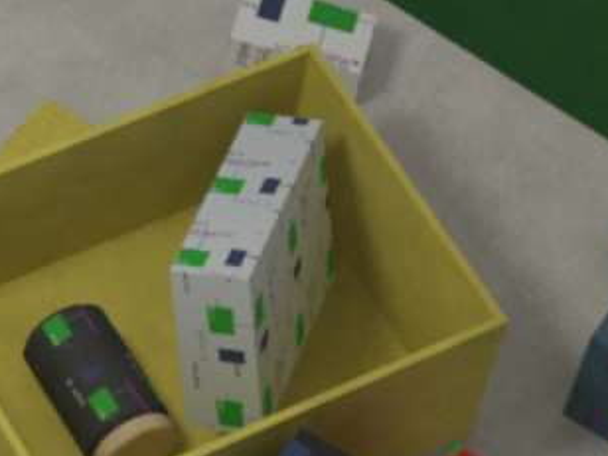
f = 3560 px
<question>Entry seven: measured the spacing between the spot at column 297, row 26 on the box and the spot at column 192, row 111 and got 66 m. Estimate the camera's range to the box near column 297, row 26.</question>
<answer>3.06 m.</answer>
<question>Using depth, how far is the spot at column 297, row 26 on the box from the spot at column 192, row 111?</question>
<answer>Roughly 0.22 m. The 66 m figure must have the wrong number or unit.</answer>
